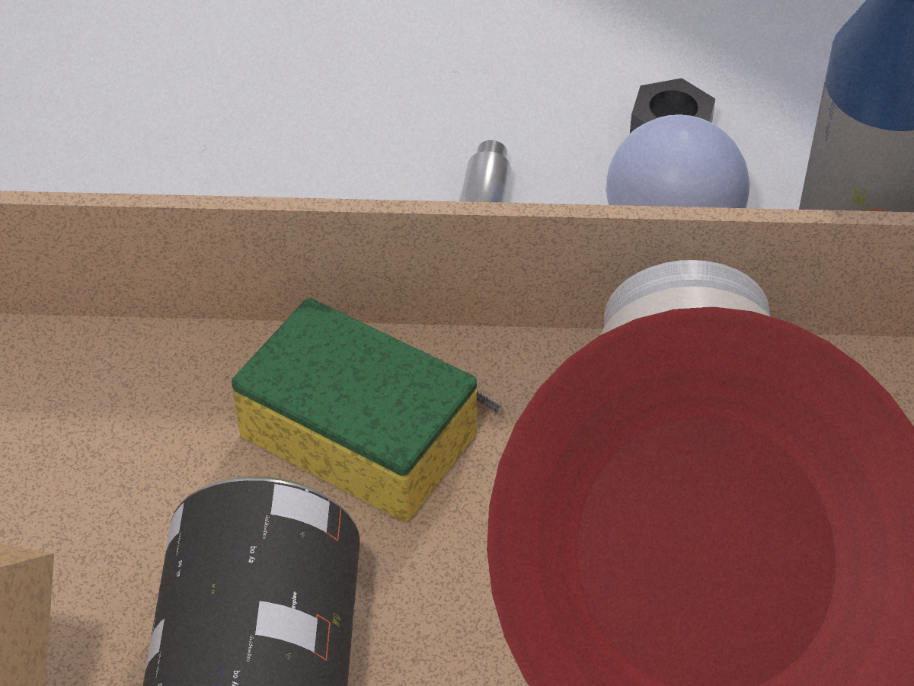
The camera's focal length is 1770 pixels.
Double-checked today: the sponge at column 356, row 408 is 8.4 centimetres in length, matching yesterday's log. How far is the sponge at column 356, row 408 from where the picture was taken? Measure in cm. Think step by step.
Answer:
Actual size = 8.4 cm, as given
Endpoints: (255, 353), (457, 458)
Apparent size = √((457 - 255)² + (458 - 353)²) = 228 px
Distance from the camera = focal length · actual size / apparent size = 1770 · 8.4 / 228 = 65.2 cm
